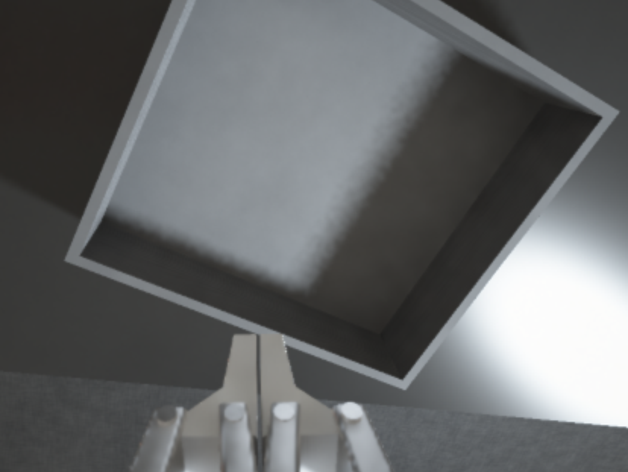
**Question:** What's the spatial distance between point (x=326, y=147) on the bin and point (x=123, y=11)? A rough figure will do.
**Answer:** 0.18m.

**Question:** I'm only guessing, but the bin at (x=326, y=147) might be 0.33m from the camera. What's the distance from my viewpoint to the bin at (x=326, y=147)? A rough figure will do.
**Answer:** 0.34m.

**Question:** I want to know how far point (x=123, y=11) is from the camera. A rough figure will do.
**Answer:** 0.27m.

